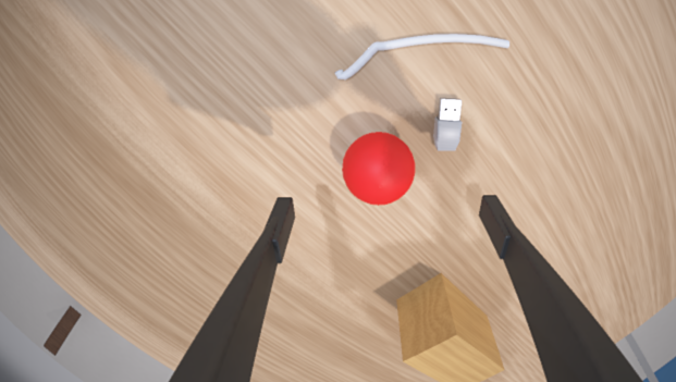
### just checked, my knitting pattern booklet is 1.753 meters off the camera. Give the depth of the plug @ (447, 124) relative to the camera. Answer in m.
about 0.179 meters

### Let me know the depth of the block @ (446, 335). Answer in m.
about 0.198 meters

